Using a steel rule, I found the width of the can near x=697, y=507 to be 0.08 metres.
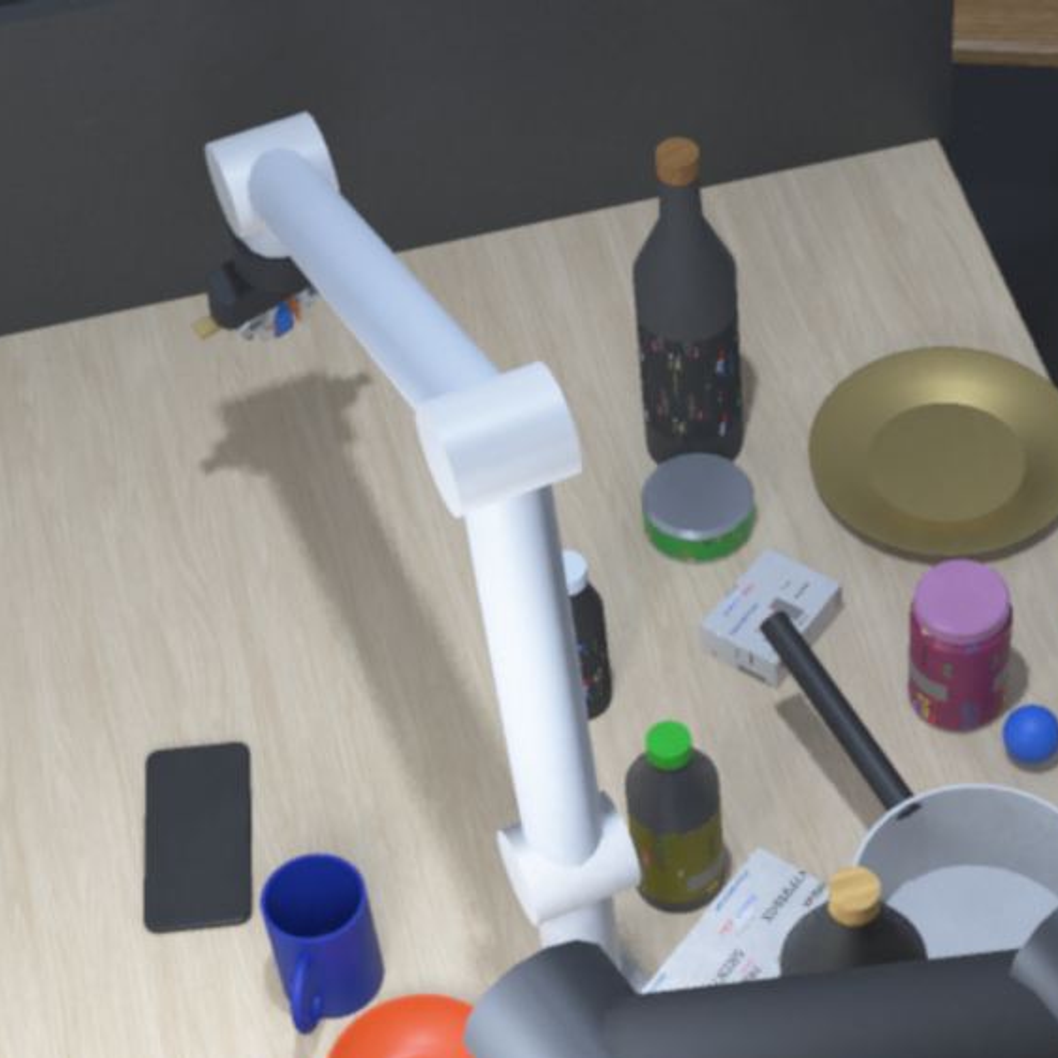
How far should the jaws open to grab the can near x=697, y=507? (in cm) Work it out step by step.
Physical size ≈ 8.0 cm, as given
No estimate is needed, so the answer is 8.0 cm.
